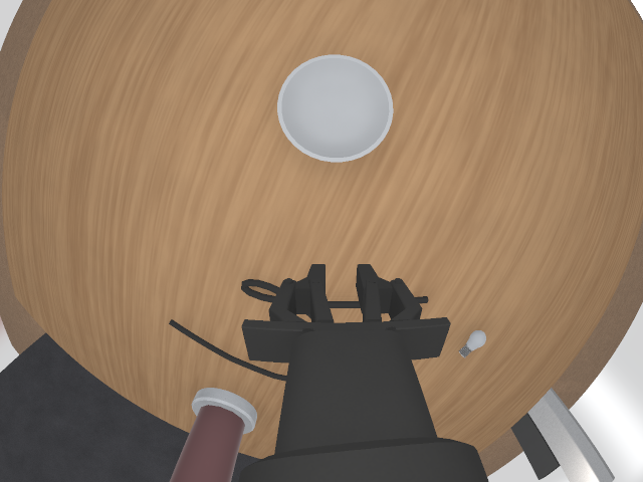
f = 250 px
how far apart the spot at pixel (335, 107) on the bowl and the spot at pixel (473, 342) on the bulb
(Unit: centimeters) About 26.2 cm apart.
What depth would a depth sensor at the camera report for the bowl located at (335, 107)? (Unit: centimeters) That's 16.8 cm.
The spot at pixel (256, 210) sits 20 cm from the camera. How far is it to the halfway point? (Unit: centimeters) That comes to 10 cm.
